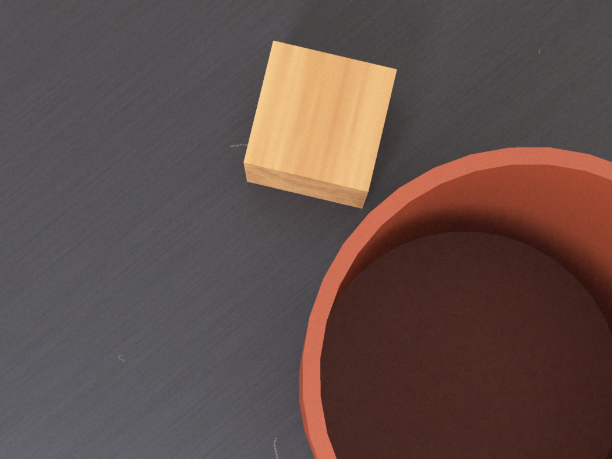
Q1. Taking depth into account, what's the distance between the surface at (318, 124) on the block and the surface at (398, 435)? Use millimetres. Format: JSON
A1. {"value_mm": 76}

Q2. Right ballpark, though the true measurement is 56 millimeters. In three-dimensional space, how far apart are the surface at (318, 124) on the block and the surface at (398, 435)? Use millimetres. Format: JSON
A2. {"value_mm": 56}

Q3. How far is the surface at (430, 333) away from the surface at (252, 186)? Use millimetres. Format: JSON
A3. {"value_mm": 41}

